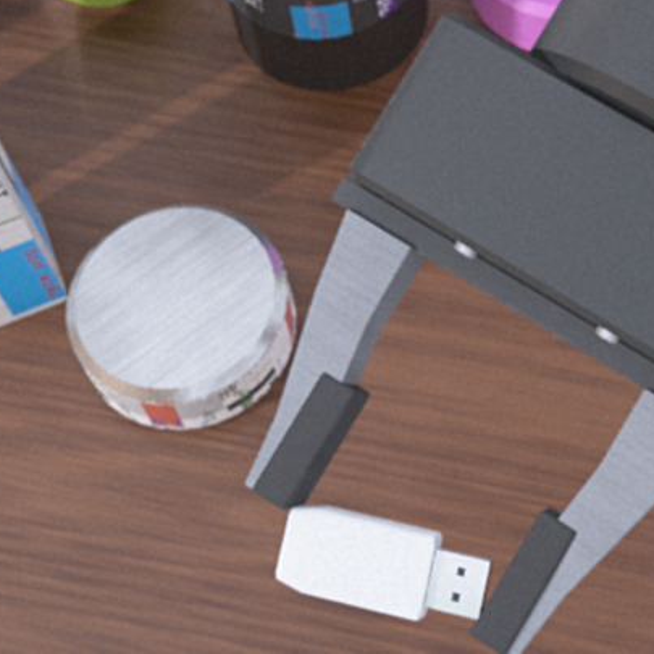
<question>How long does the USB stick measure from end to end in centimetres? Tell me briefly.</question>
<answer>The longest visible dimension of the USB stick is 4.4 centimetres.</answer>
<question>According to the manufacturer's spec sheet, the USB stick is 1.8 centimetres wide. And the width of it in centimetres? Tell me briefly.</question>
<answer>In reality, the USB stick is 1.8 centimetres wide.</answer>
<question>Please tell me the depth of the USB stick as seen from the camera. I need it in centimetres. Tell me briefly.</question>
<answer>The z-distance from the camera to the USB stick is 32.3 centimetres.</answer>
